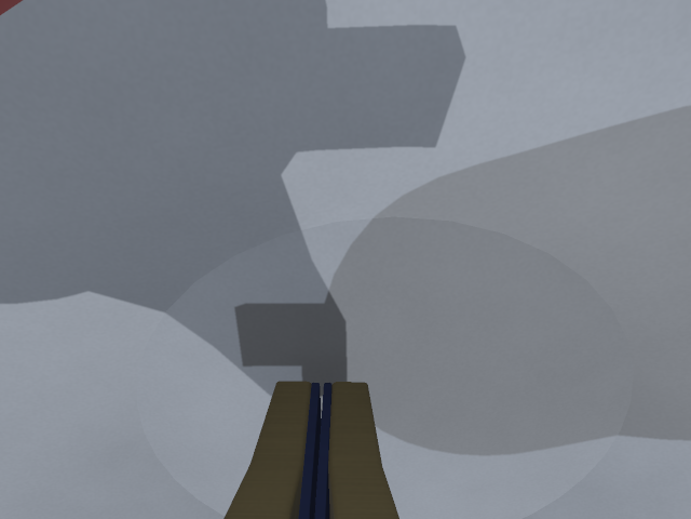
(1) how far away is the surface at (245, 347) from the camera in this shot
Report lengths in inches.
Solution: 3.8 inches
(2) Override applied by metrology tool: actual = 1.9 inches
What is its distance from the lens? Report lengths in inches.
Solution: 1.9 inches
